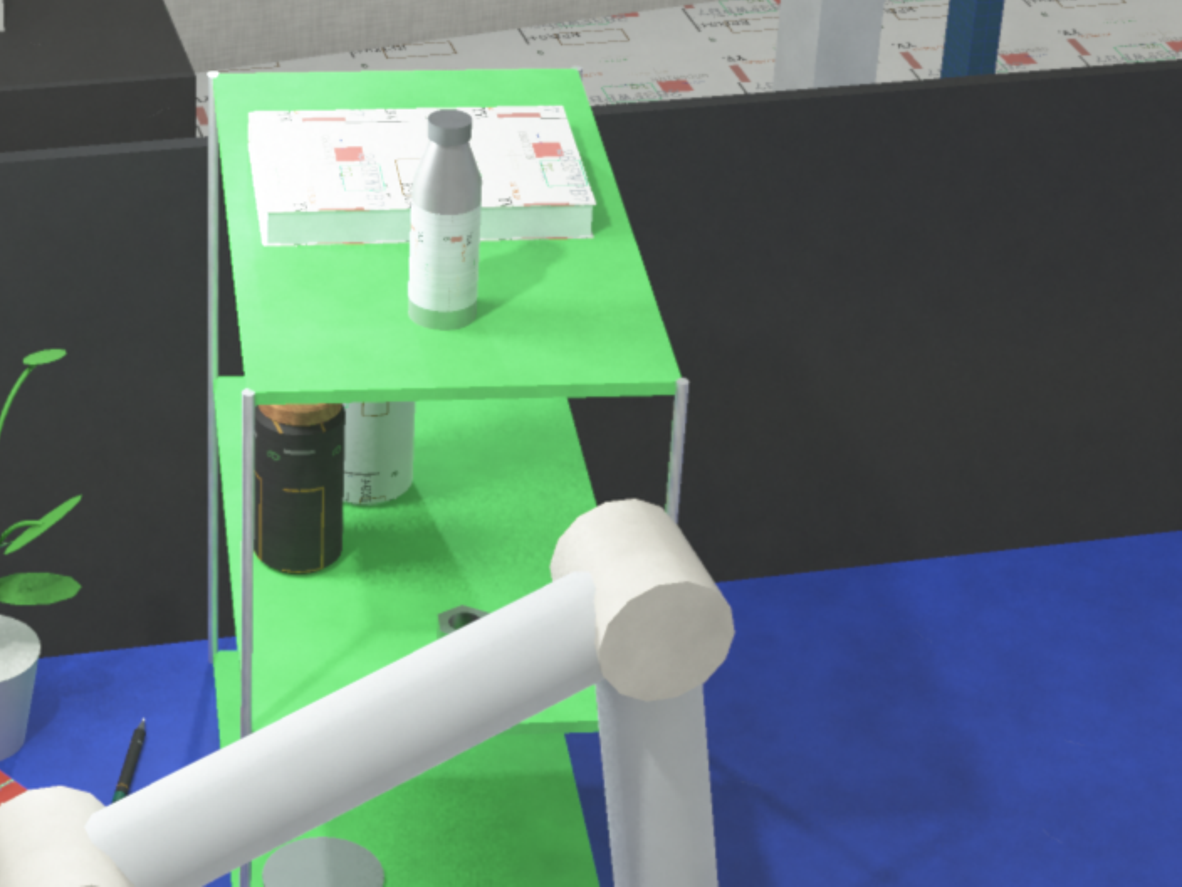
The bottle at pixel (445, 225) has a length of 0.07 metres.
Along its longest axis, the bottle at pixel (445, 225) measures 0.07 metres.
